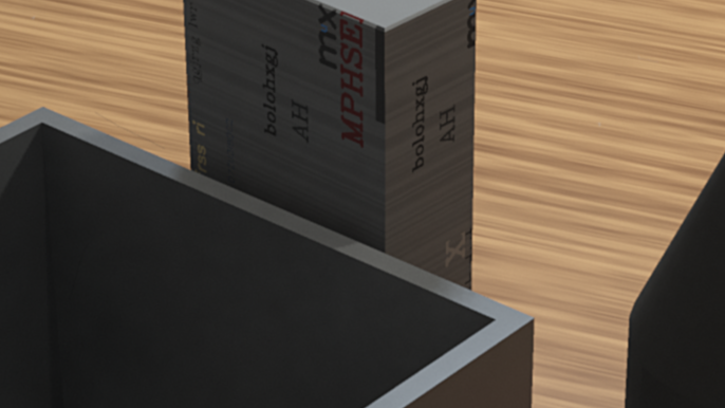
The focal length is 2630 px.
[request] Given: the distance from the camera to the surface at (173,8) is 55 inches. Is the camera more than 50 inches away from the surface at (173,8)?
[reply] Yes.
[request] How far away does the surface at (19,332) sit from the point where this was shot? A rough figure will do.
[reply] The depth is 40 inches.
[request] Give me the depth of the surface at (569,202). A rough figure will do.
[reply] The camera is 48 inches from the surface at (569,202).
